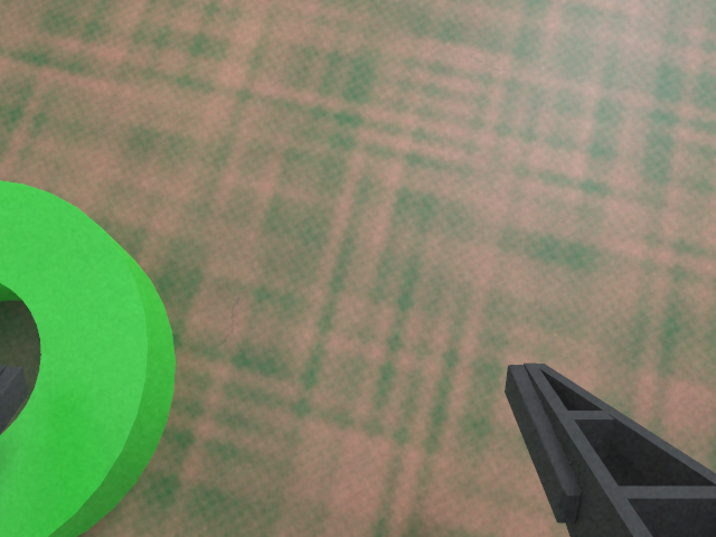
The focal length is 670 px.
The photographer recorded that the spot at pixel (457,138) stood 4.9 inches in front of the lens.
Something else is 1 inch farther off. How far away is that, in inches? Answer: 5.9
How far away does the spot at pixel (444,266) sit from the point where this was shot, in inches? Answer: 4.6
